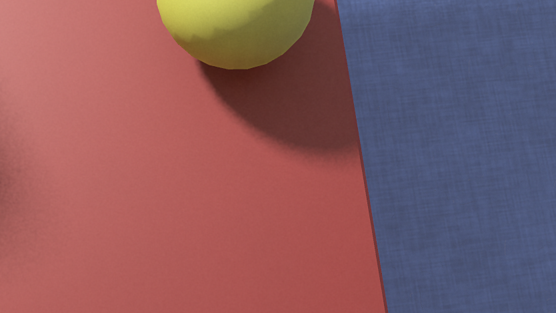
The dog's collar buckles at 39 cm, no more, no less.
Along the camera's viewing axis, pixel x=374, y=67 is 151 cm out.
